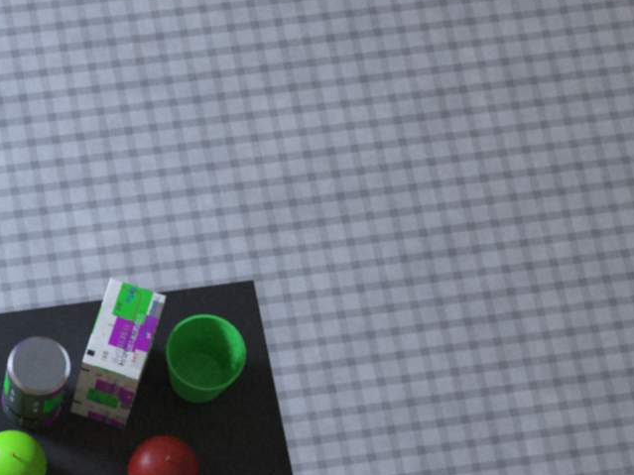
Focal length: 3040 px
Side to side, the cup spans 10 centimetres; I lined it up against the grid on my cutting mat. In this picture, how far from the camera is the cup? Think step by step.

Real size = 10.0 cm, as given
Endpoints: (173, 385), (232, 325)
Apparent size = √((232 - 173)² + (385 - 325)²) = 84 px
Depth = focal length · real size / apparent size = 3040 · 10.0 / 84 = 361.9 cm
